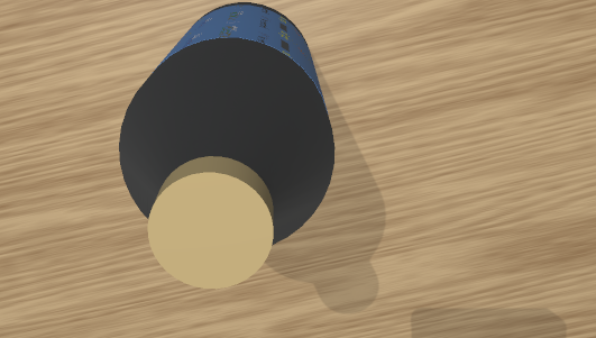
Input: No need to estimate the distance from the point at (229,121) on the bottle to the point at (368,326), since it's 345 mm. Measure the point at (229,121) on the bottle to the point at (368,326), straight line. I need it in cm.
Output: 34.5
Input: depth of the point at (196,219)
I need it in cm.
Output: 24.3
